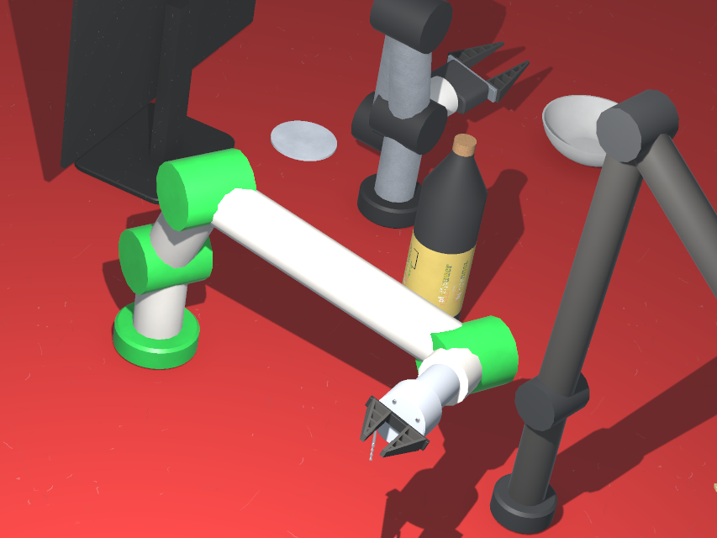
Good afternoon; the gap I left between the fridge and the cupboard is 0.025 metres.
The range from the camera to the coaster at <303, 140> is 3.27 metres.
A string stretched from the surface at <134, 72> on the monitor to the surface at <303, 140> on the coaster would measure 0.37 metres.
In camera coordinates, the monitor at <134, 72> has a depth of 3 metres.
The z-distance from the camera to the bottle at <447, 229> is 2.81 metres.
